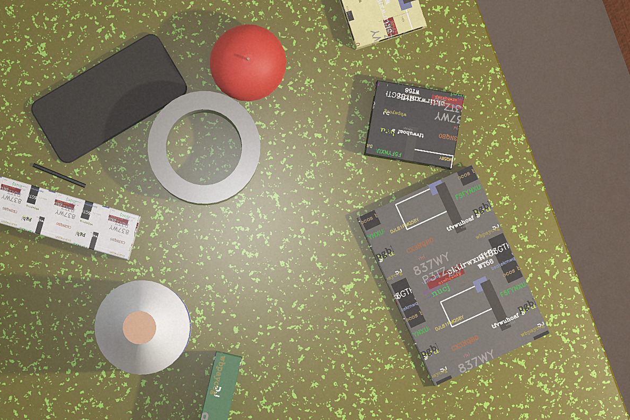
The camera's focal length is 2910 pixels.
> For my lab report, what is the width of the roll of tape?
0.11 m
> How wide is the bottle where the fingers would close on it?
0.09 m
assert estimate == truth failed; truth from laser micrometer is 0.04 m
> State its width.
0.04 m
